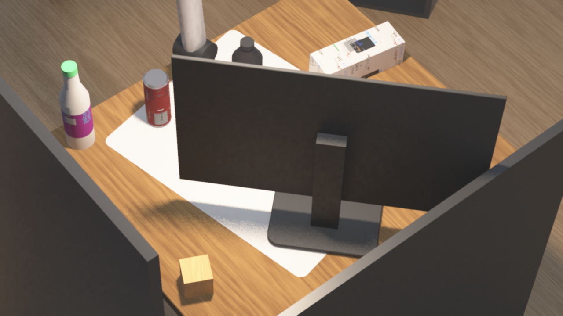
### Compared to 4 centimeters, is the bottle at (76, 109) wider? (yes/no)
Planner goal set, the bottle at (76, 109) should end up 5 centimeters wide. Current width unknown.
Yes

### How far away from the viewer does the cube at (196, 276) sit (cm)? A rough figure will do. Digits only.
251

